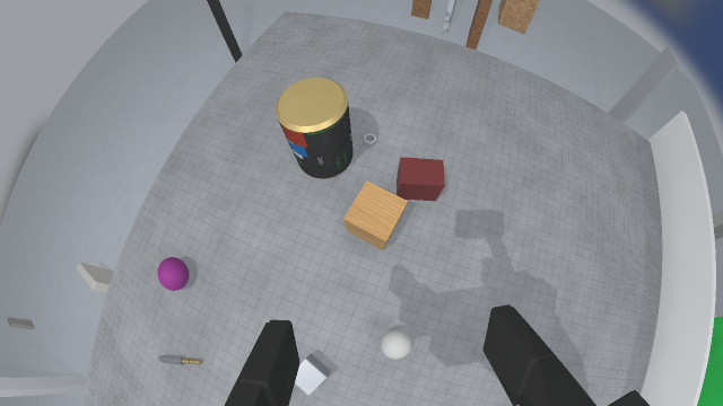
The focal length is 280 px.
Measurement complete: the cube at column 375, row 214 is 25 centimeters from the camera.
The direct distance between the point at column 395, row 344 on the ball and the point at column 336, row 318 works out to 7 centimeters.
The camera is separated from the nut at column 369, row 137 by 33 centimeters.
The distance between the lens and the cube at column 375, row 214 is 25 centimeters.
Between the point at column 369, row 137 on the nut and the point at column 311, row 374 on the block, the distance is 26 centimeters.
